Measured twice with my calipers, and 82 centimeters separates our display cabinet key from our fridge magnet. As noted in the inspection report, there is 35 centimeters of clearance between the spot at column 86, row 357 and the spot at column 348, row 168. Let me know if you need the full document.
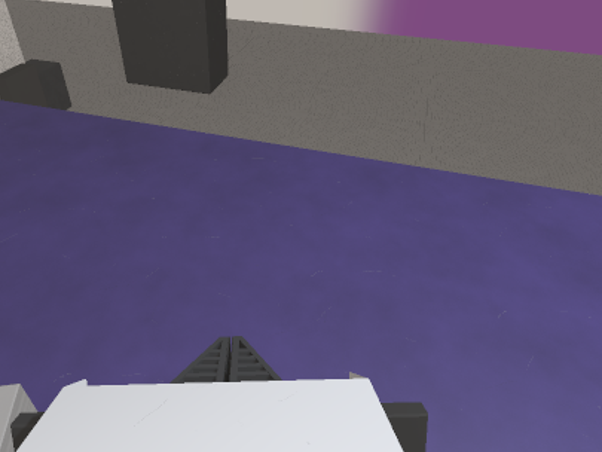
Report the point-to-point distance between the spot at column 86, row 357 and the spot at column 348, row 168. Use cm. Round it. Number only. 35
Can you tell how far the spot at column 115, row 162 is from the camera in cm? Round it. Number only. 50
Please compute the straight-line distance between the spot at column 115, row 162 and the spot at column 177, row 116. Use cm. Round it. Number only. 226
